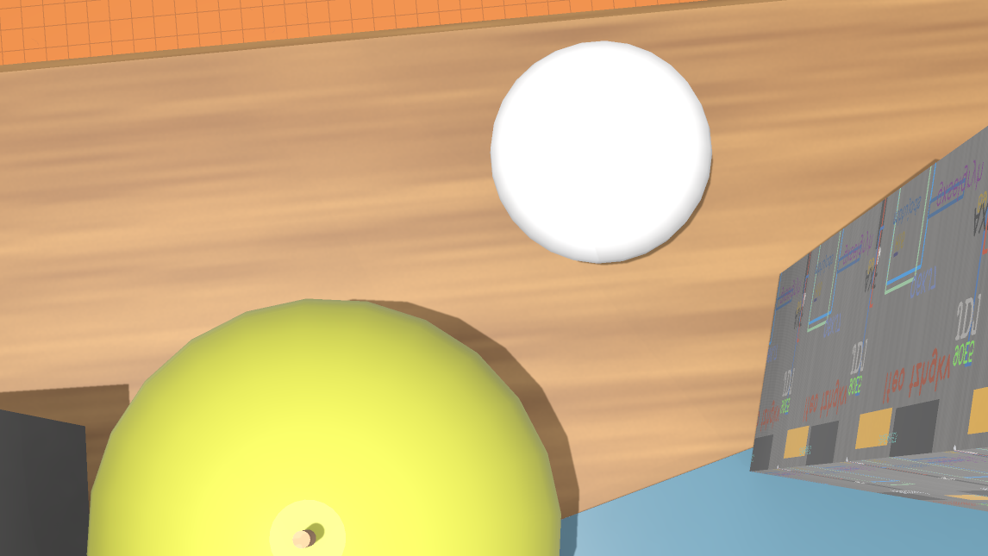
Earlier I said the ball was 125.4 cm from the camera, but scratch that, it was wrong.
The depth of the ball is 29.7 cm.
